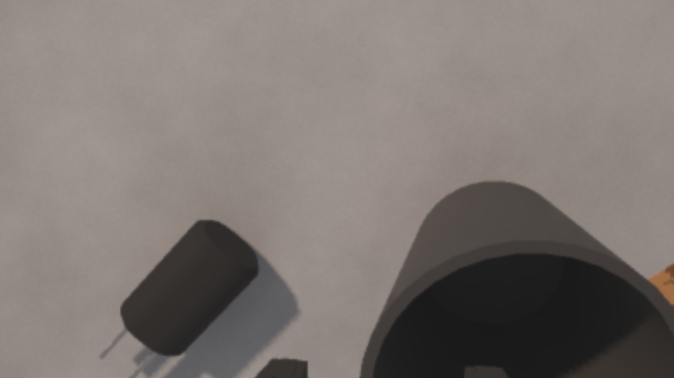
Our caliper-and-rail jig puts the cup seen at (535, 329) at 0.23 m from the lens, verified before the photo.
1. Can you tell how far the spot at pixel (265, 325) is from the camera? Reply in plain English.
Depth: 0.256 m.
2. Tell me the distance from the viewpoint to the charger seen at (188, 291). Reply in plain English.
0.231 m from the camera.
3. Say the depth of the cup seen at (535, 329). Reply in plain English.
The depth is 0.23 m.
